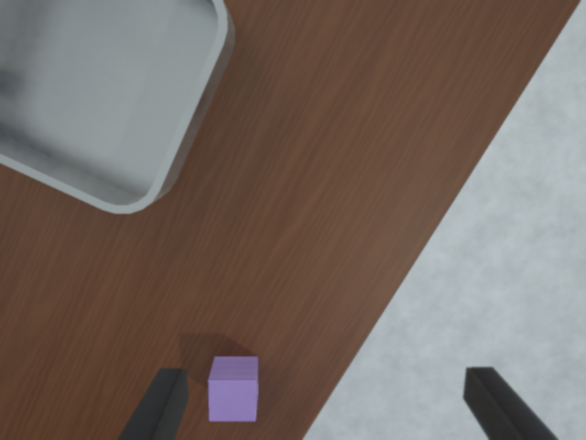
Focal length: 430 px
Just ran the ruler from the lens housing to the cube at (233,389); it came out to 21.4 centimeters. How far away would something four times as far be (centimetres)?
85.6 centimeters
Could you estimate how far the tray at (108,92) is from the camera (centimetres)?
20 centimeters
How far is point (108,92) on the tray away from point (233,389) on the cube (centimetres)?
15.5 centimeters
